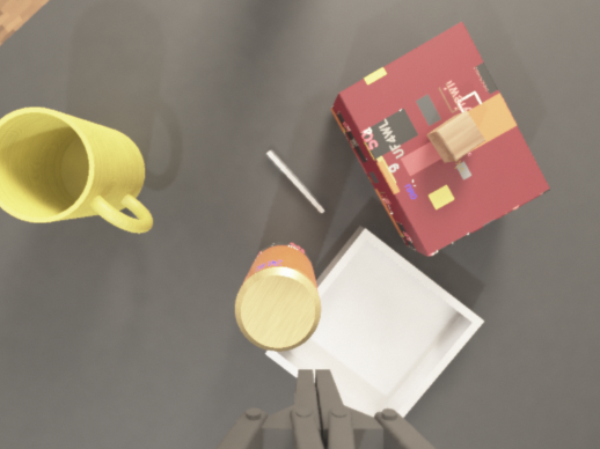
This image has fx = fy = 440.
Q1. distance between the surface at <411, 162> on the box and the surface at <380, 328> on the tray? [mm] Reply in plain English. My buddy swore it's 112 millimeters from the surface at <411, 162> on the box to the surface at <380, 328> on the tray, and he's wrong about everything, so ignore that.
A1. Straight-line distance, the surface at <411, 162> on the box to the surface at <380, 328> on the tray: 159 millimeters.

